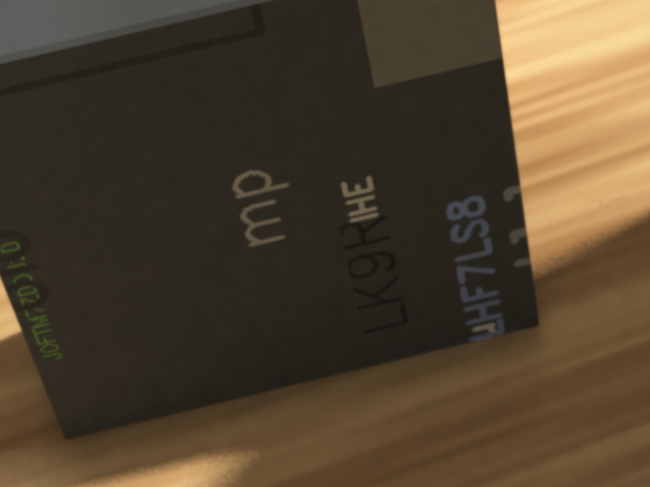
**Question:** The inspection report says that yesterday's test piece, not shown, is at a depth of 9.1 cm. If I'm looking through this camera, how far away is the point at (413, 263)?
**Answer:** approx. 34.3 cm

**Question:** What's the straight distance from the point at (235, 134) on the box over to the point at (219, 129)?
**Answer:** approx. 0.3 cm

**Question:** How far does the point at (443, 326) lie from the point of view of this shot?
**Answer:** approx. 35.5 cm

